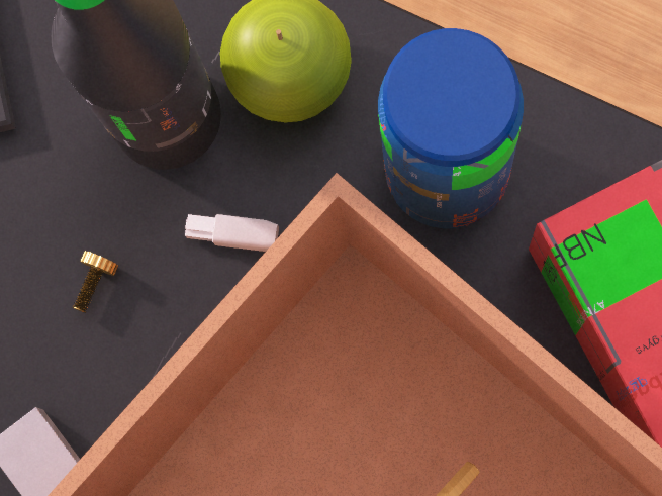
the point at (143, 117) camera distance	76.2cm.
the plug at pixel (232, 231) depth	84cm.
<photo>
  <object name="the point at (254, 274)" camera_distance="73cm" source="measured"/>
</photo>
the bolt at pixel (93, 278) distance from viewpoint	84.5cm.
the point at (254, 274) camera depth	73cm.
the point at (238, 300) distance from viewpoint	72.8cm.
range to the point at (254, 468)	83.1cm.
